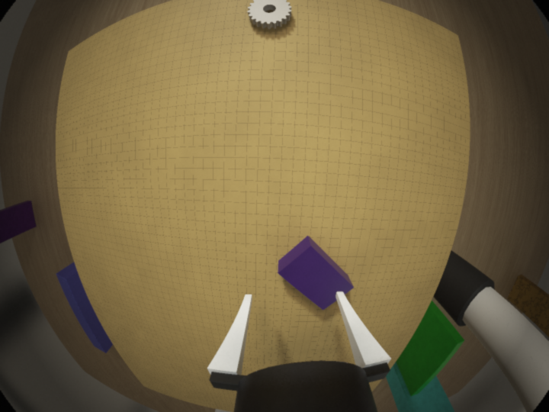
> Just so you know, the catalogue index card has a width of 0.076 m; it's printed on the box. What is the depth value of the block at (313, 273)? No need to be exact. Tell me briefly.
The camera is separated from the block at (313, 273) by 0.16 m.
